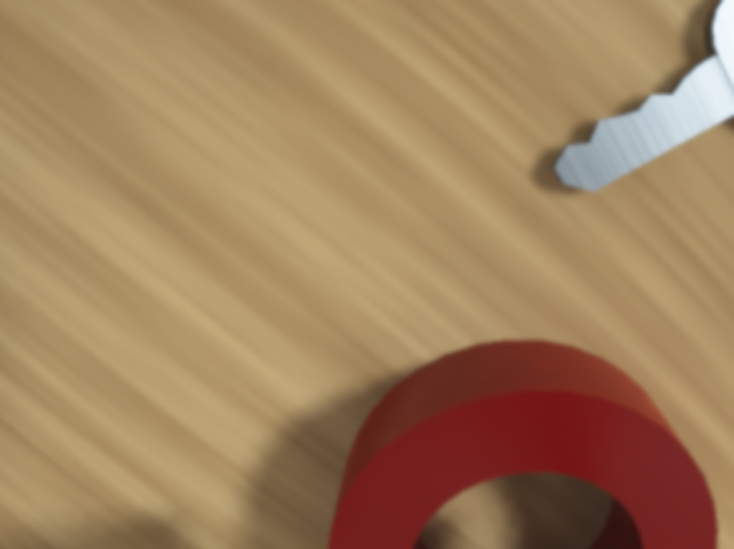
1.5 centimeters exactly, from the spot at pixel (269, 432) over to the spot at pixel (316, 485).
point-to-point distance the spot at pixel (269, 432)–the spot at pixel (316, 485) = 1.5 centimeters.
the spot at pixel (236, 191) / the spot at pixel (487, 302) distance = 5 centimeters.
